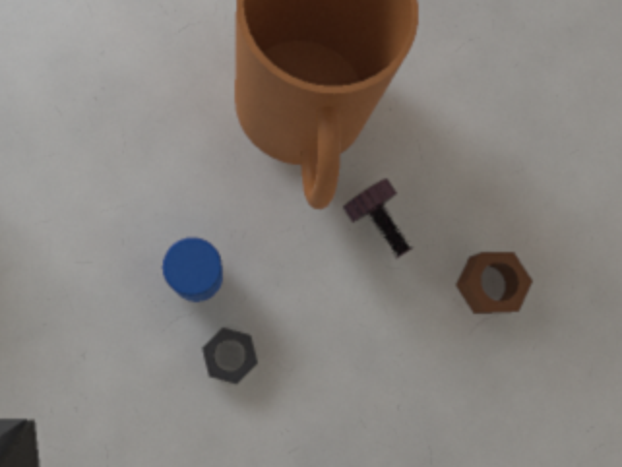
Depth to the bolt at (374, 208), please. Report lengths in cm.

32.7 cm

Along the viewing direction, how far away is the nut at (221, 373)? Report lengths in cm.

30.7 cm

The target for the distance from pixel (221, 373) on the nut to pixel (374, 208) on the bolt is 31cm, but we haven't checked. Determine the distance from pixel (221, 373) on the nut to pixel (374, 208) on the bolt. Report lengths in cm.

11.6 cm

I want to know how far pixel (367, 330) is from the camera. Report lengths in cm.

33.4 cm

